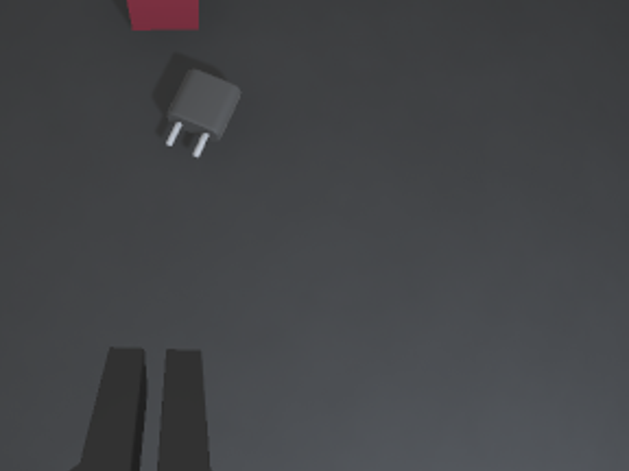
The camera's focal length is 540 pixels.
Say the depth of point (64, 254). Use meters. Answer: 0.315
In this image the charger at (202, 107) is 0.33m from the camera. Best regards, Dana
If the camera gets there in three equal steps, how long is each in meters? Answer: 0.11
